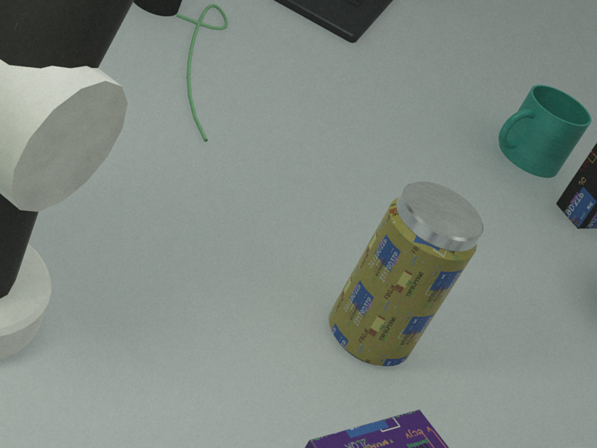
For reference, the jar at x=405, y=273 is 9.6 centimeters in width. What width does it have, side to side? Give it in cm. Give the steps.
Actual span = 9.6 cm, as given
So the width is 9.6 cm.
